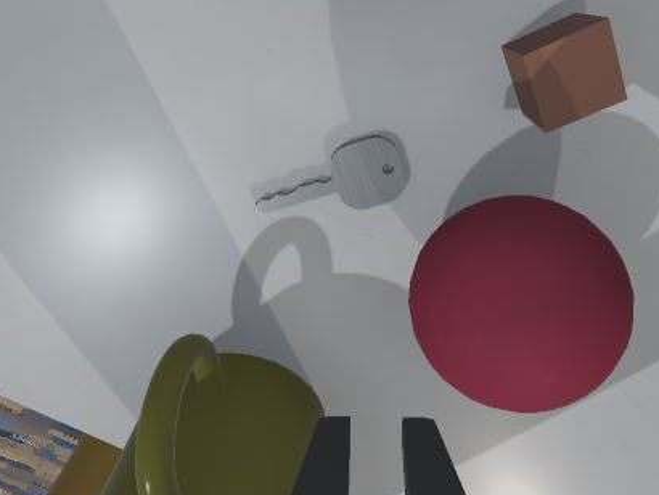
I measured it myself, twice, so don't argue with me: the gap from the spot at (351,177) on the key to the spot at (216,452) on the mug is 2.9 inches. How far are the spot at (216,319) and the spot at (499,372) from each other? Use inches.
3.4 inches.
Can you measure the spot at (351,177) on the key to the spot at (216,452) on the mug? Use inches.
2.9 inches.
